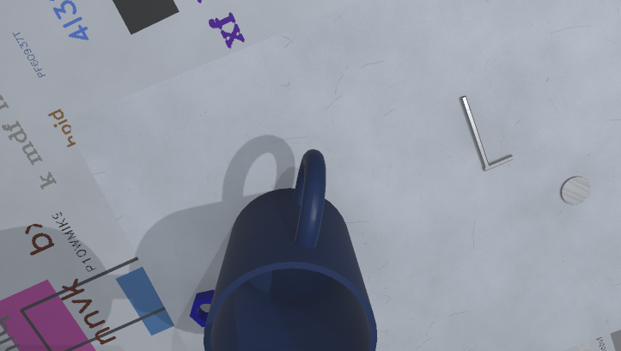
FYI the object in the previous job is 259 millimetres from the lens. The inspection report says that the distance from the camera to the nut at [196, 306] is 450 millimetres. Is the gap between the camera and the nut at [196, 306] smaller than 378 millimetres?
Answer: no
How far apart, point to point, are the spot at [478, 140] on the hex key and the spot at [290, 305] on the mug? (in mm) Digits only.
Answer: 214
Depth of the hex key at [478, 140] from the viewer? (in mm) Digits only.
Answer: 431
